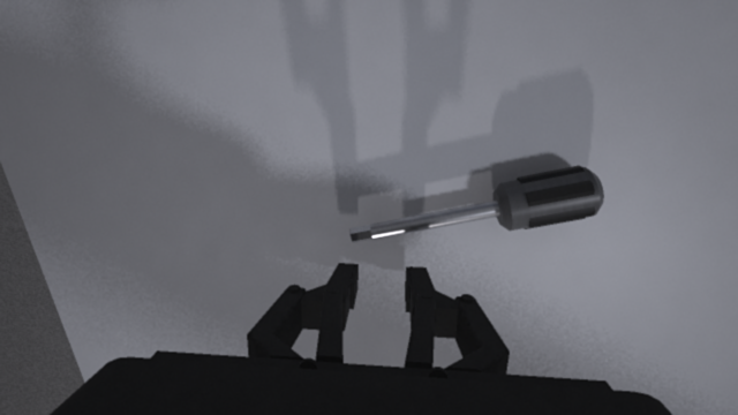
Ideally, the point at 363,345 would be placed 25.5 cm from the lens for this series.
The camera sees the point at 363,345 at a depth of 19.9 cm.
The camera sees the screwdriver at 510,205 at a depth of 15.3 cm.
